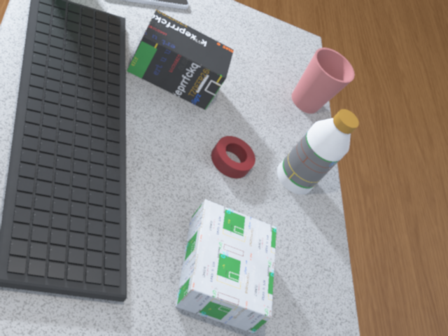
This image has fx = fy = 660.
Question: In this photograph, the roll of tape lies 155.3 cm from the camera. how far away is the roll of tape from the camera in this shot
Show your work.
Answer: Depth = 155.3 cm, as given
So the depth is 155.3 cm.
